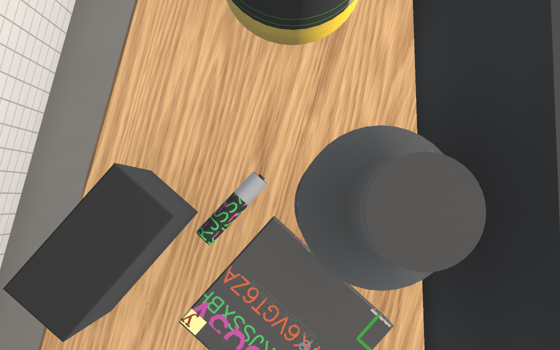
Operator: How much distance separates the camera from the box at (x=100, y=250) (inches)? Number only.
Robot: 13
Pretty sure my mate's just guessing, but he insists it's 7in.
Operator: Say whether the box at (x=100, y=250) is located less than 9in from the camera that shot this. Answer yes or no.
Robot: No.
